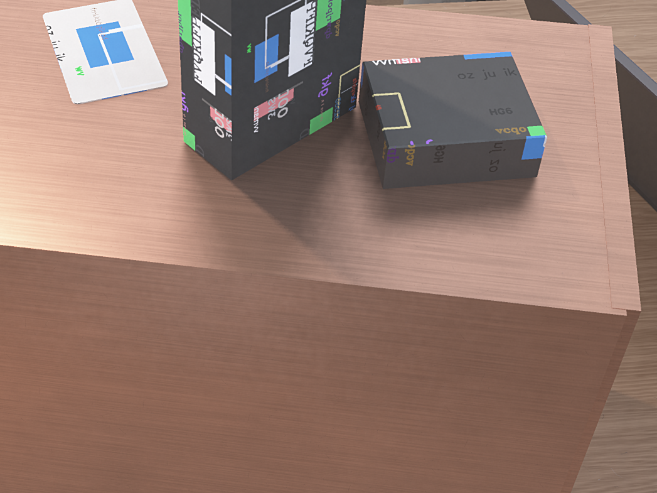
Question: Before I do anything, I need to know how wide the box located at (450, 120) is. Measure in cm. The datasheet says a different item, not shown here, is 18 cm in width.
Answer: 8.7

